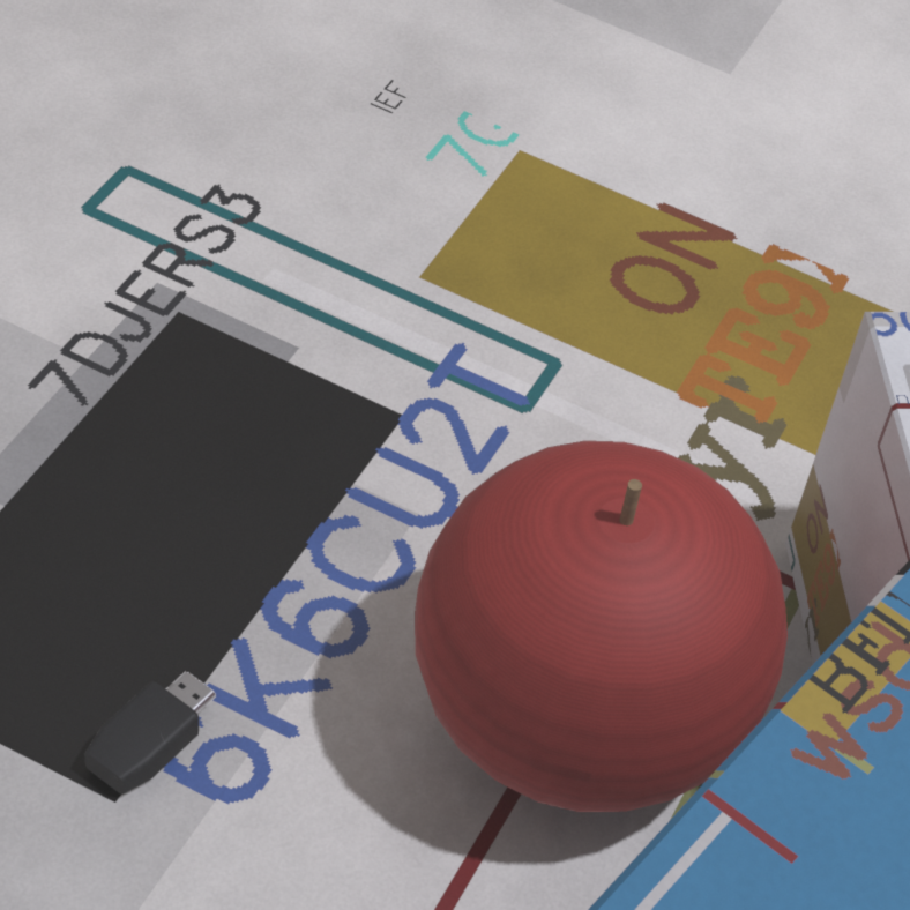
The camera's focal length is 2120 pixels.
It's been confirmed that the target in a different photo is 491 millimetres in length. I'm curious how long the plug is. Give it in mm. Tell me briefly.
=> 28 millimetres, roughly.
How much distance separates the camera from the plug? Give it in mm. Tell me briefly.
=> It's roughly 405 millimetres from the lens.
